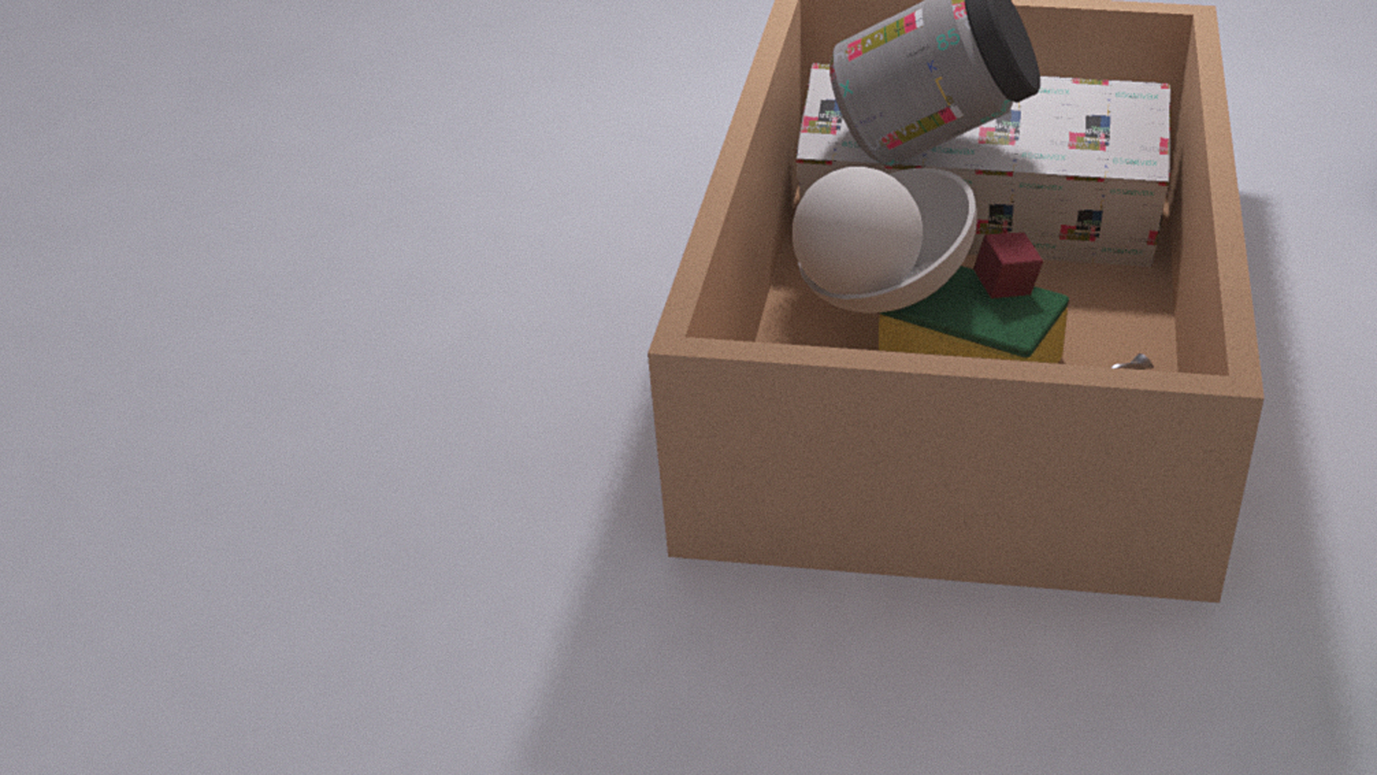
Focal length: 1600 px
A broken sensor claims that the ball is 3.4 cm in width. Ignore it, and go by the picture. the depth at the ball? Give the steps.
True span ≈ 6.4 cm
Edge pixels: (793, 230), (921, 230)
Span in pixels = 921 - 793 = 128 px
Distance from the camera = focal length · true span / span in pixels = 1600 · 6.4 / 128 = 80.0 cm
